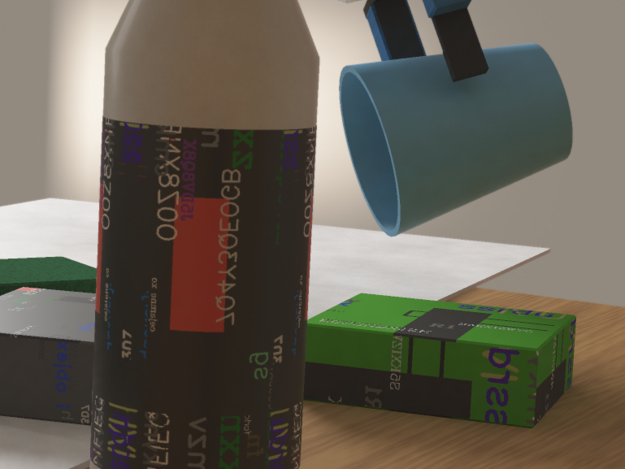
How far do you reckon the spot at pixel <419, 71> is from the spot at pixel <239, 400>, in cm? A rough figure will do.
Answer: 34
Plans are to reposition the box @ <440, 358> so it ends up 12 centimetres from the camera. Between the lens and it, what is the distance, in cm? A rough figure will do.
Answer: 62
